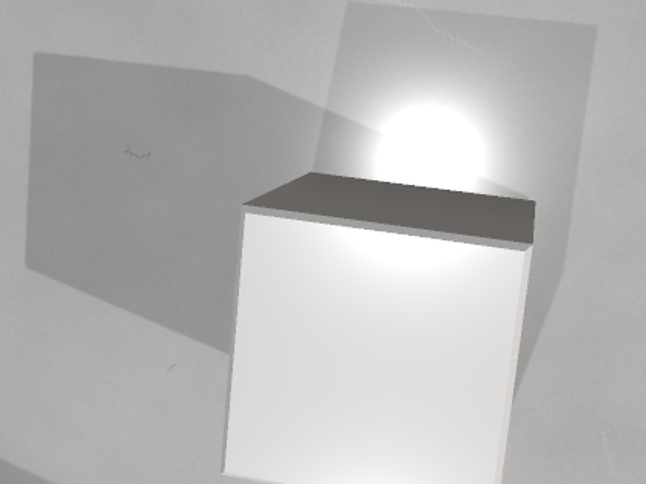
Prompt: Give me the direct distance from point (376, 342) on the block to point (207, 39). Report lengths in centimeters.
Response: 8.8

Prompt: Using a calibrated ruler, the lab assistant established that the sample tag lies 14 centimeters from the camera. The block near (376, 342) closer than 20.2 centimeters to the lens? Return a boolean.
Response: True

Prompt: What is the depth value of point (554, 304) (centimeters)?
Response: 20

